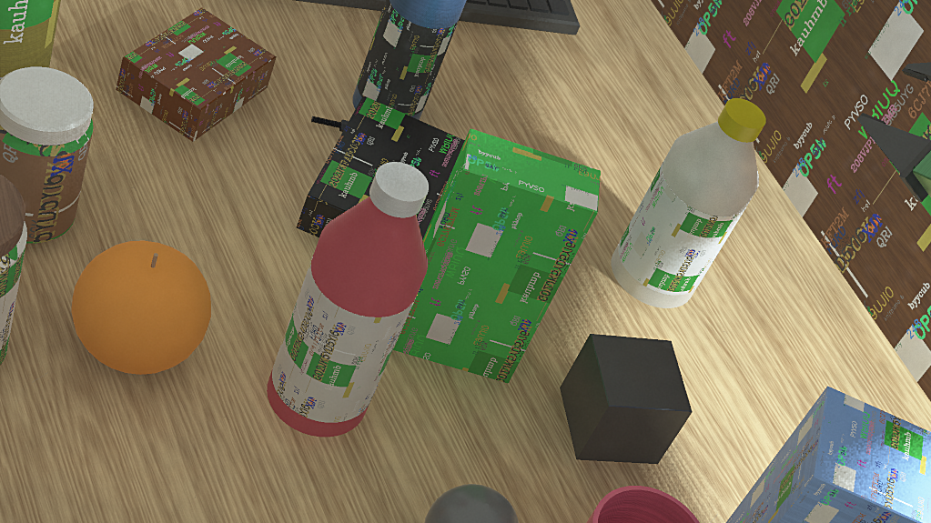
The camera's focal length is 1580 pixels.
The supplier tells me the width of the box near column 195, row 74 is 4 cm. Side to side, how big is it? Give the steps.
True span = 4.0 cm (given)
Answer: 4.0 cm
